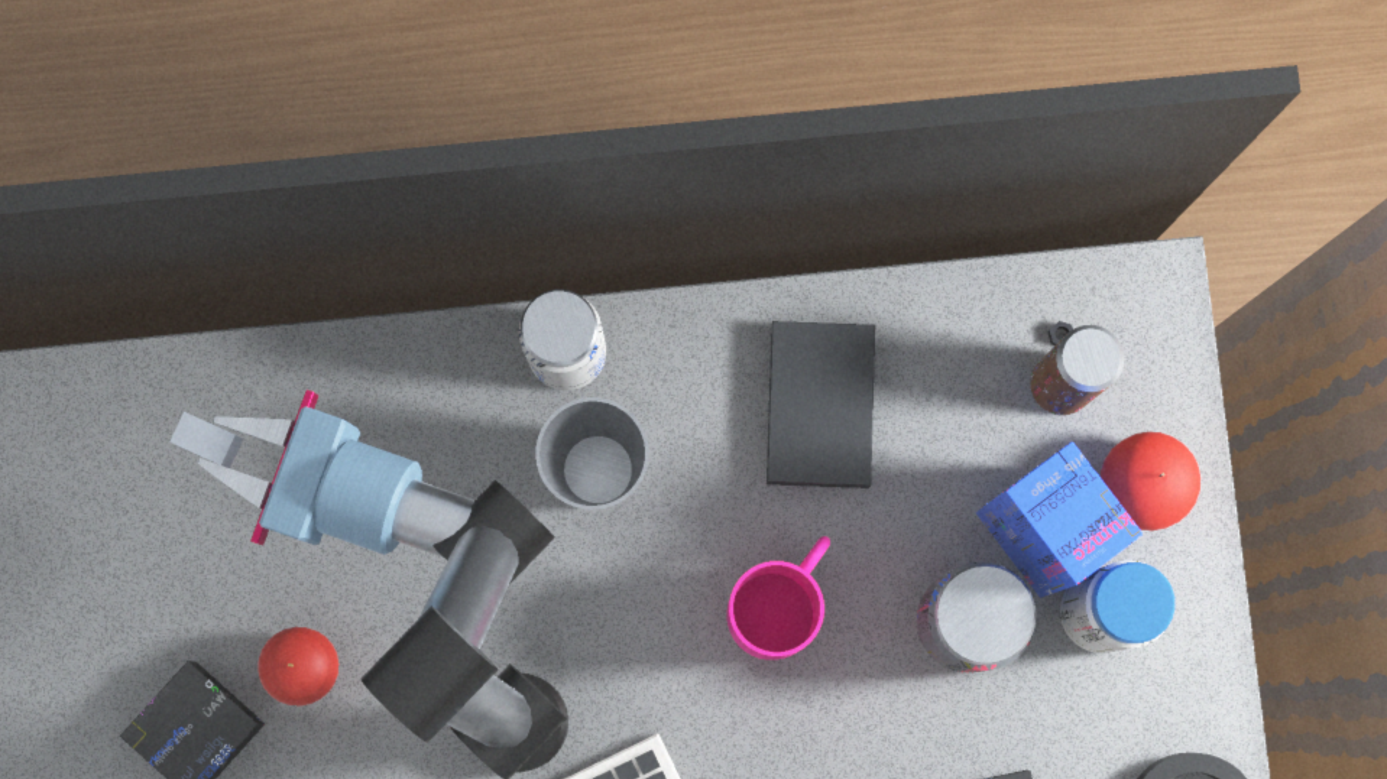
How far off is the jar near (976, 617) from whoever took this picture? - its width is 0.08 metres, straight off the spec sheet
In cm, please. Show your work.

Actual size ≈ 8.0 cm (your figure)
Edge pixels: (923, 645), (1030, 591)
Apparent size = √((1030 − 923)² + (645 − 591)²) = 120 px
Focal length ≈ 2130 px
Distance = focal length × actual size / apparent size = 2130 × 8.0 / 120 = 142.0 cm
